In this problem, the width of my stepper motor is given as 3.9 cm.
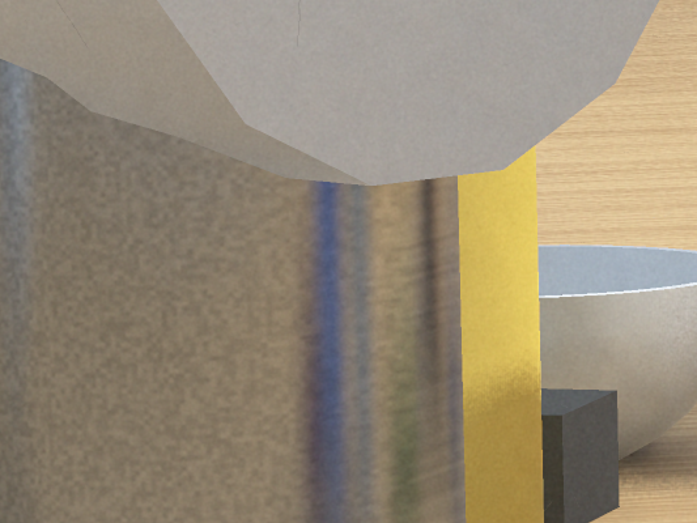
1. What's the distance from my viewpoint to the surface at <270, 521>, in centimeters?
The surface at <270, 521> sits about 72 cm away.
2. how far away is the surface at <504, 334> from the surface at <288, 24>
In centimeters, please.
Roughly 24 cm.
